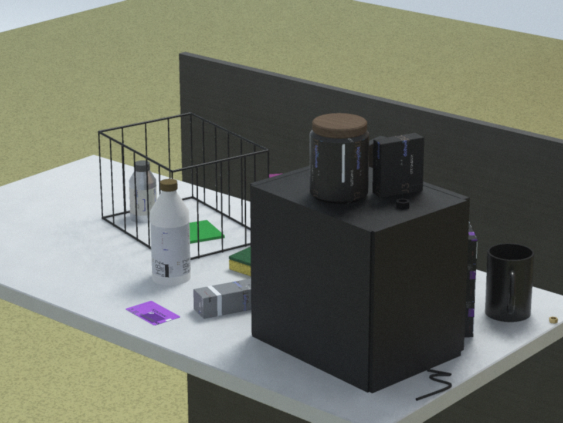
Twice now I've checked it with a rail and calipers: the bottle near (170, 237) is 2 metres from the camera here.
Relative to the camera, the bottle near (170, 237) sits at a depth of 2 metres.
